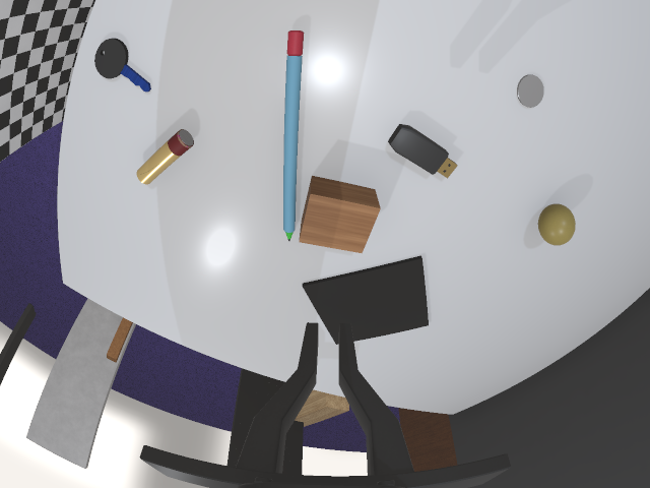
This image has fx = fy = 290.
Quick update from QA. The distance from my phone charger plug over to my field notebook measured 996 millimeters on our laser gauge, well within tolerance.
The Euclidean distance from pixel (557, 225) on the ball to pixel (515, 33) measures 149 millimeters.
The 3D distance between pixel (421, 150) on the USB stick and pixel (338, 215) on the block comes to 68 millimeters.
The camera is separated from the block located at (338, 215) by 186 millimeters.
